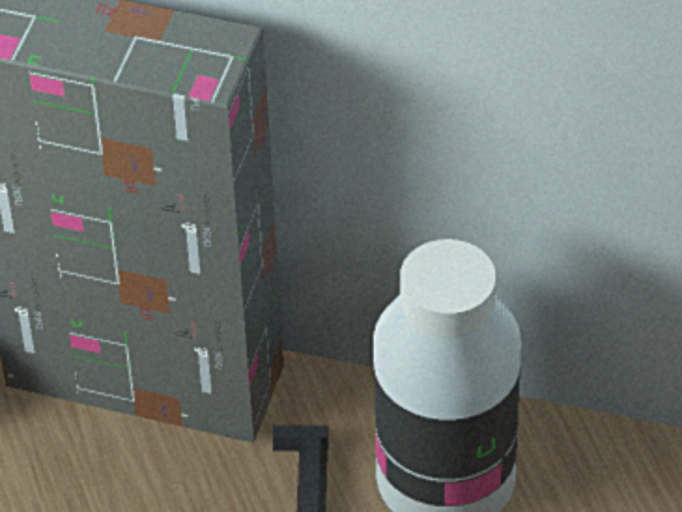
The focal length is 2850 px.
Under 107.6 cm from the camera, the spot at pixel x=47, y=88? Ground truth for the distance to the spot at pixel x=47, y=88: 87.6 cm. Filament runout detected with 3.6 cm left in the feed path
yes

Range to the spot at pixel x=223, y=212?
about 89.7 cm

